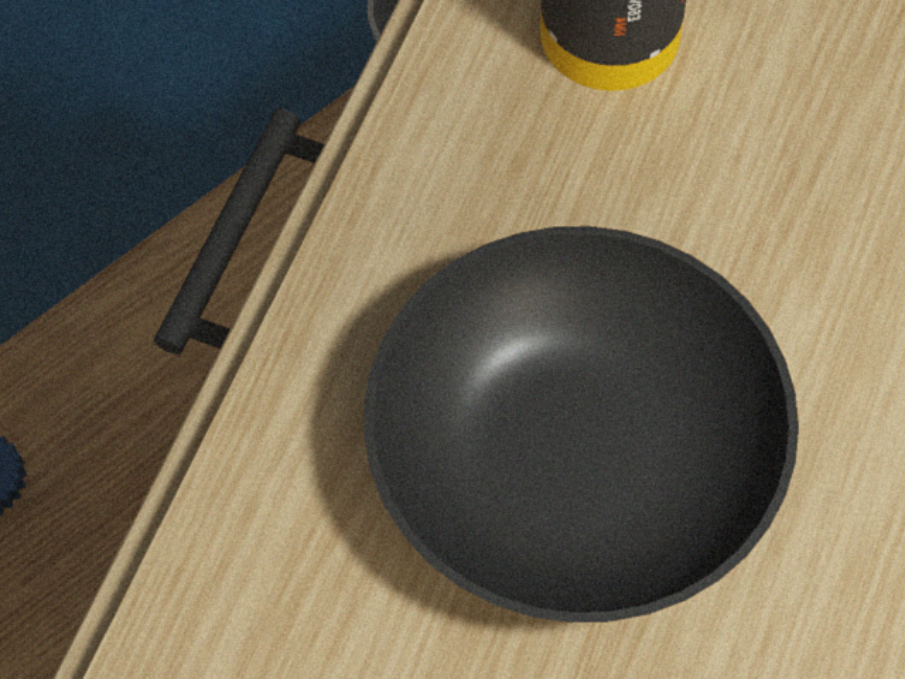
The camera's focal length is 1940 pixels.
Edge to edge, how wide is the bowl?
Looks like 12.8cm.
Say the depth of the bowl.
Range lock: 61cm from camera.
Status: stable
The camera is 61cm from the bowl.
